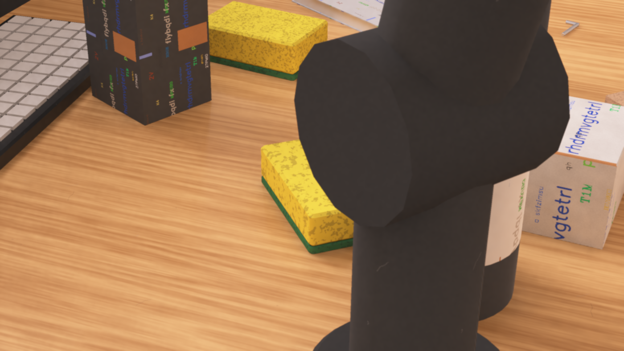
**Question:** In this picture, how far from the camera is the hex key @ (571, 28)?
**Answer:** approximately 1.023 m

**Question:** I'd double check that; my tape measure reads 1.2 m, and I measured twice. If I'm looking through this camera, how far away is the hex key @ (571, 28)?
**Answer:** 1.2 m

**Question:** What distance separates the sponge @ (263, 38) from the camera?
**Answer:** approximately 1.071 m

